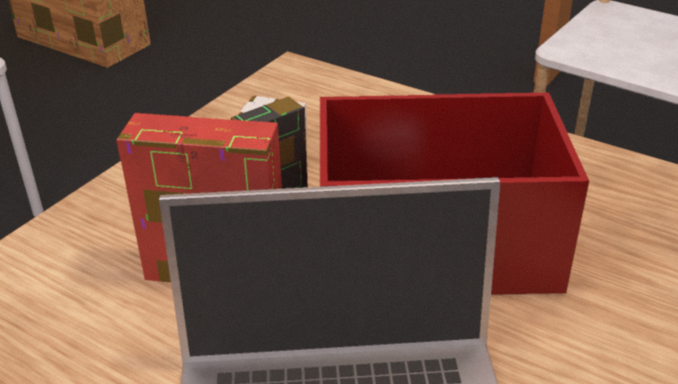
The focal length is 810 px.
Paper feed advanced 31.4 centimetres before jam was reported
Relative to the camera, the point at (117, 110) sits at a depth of 268.7 centimetres.
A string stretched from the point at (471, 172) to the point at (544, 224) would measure 20.6 centimetres.
